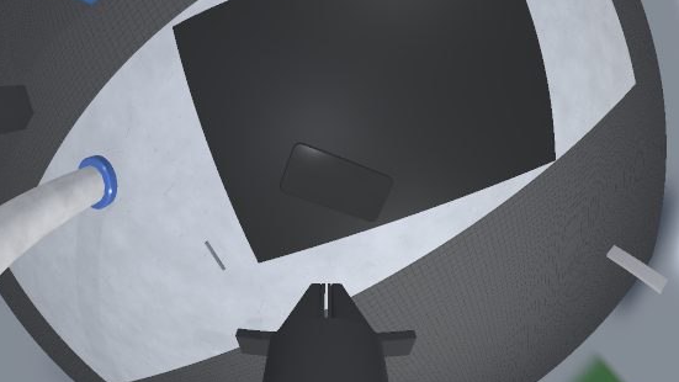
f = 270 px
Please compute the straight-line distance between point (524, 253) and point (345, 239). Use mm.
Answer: 1866 mm
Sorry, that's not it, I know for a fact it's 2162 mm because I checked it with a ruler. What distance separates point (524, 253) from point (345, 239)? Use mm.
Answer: 2162 mm
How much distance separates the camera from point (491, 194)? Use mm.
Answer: 474 mm
